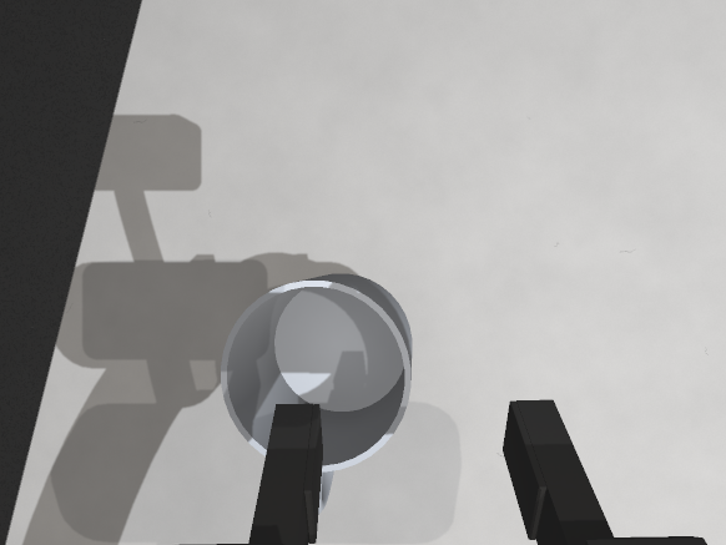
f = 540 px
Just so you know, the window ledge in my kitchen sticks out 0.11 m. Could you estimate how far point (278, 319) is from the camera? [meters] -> 0.343
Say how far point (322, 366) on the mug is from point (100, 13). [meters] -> 1.05
